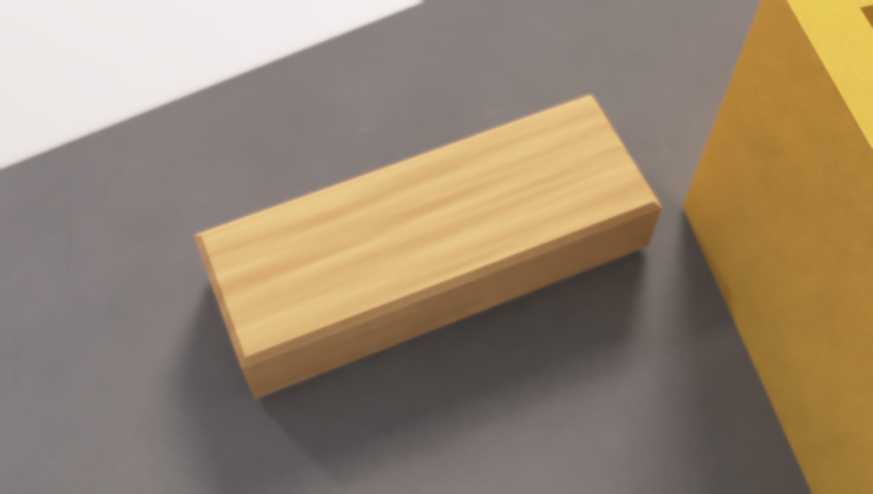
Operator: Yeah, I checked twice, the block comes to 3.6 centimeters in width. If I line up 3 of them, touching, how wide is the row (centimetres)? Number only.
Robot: 10.8
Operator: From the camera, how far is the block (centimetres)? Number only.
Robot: 21.5
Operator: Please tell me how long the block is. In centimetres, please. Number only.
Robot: 9.2
